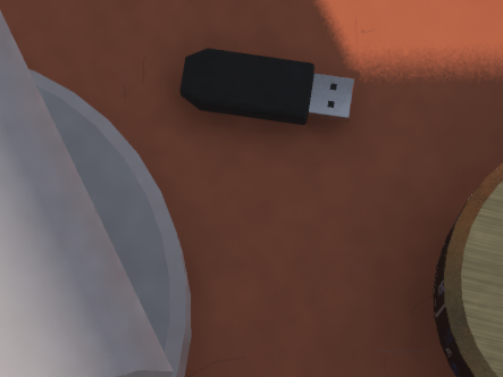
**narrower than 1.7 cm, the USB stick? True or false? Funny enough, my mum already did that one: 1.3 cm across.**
True

